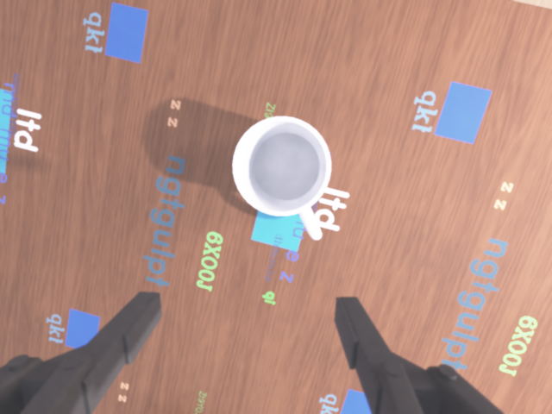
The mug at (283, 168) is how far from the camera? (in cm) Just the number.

30.8

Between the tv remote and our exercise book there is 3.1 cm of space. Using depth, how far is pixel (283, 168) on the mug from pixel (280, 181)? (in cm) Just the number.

1.5

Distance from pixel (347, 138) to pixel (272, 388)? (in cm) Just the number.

32.1

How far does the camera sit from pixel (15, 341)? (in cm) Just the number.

37.6

